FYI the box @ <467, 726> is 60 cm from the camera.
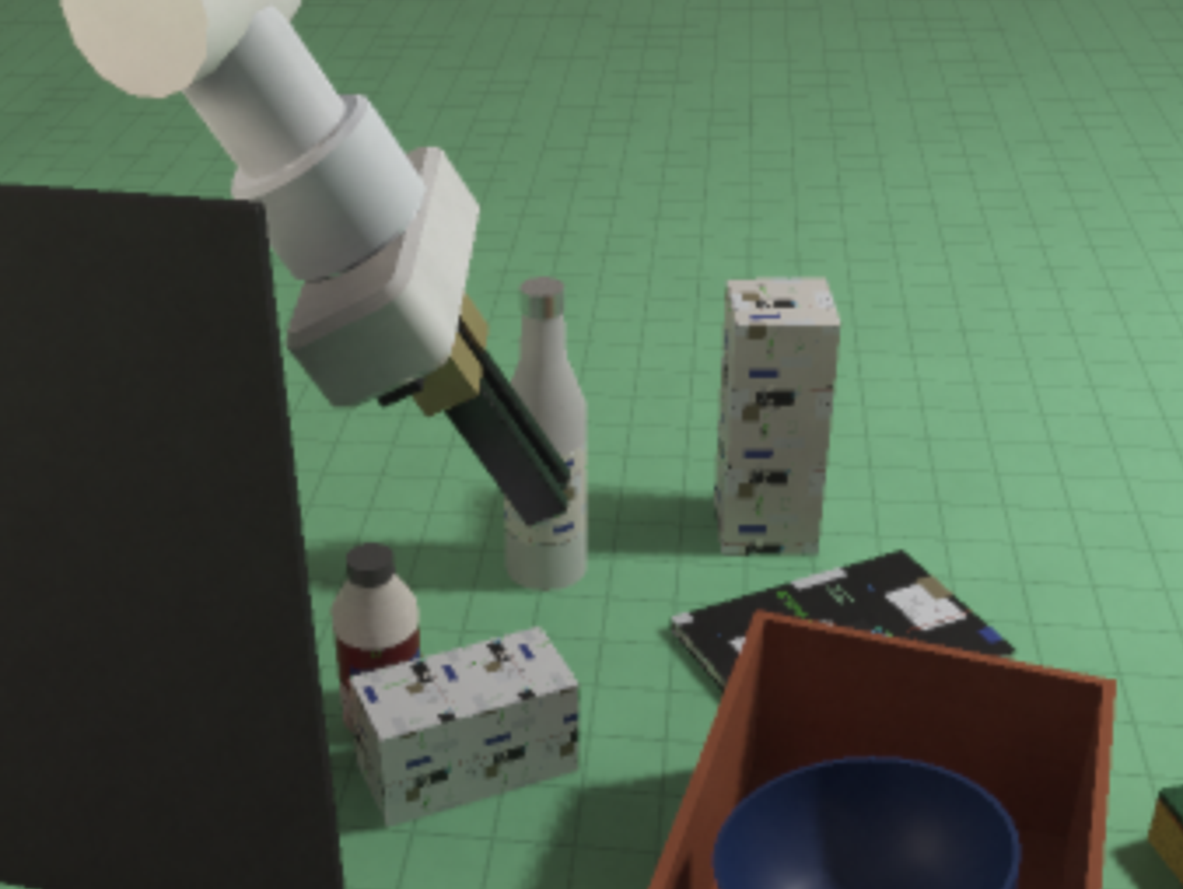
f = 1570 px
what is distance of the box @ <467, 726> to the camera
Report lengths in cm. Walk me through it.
Distance = 60.0 cm (as stated)
Answer: 60.0 cm
